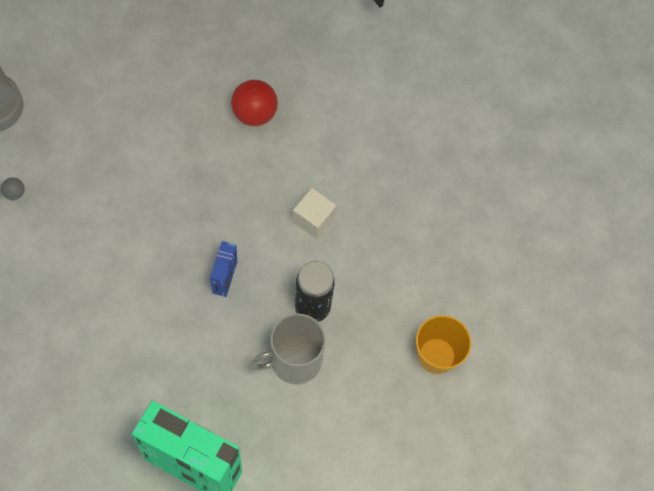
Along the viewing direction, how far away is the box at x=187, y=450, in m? 1.59 meters
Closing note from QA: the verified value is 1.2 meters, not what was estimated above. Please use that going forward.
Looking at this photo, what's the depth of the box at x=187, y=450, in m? 1.2 meters
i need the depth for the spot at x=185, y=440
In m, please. 1.2 meters
